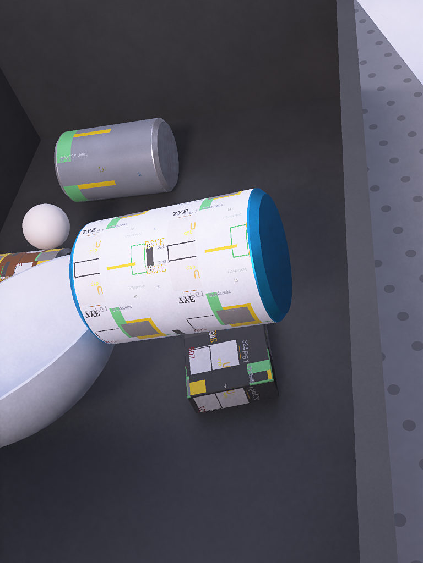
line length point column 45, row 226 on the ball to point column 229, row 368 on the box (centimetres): 19.7
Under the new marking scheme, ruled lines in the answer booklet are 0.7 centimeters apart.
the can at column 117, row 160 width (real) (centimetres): 7.2
